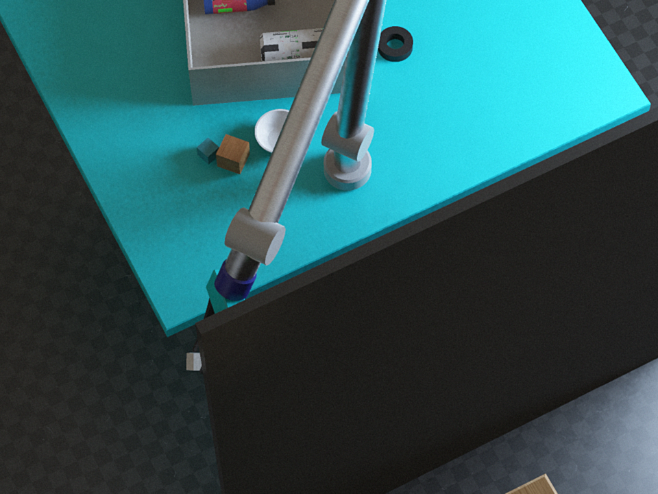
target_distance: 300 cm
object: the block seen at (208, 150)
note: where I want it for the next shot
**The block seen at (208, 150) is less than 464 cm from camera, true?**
yep

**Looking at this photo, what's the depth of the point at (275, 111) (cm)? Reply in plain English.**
I'd say 363 cm.

